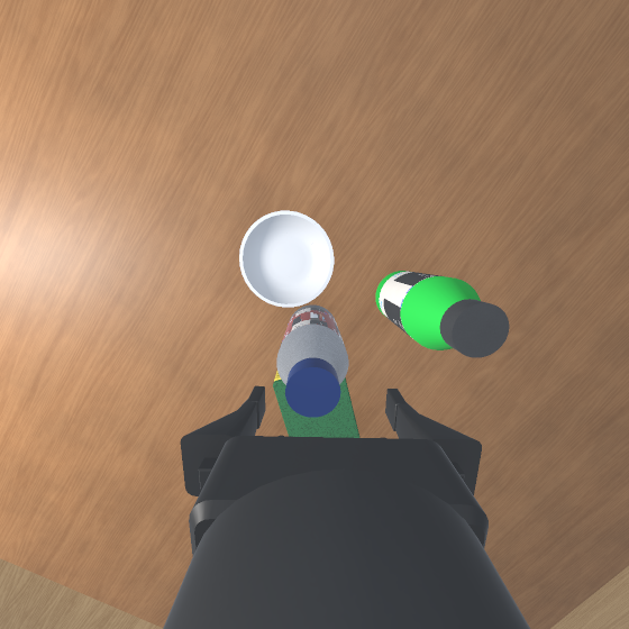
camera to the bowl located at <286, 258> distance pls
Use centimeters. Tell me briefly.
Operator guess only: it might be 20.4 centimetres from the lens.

In camera coordinates, the bowl located at <286, 258> has a depth of 24.1 centimetres.

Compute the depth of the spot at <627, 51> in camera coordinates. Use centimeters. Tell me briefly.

The camera is separated from the spot at <627, 51> by 21.1 centimetres.

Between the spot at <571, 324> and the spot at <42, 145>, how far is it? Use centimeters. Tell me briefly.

Measured in 3D, the distance from the spot at <42, 145> to the spot at <571, 324> is 52.8 centimetres.

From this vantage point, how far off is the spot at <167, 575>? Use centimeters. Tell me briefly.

Measured from the camera, the spot at <167, 575> is 33.3 centimetres away.

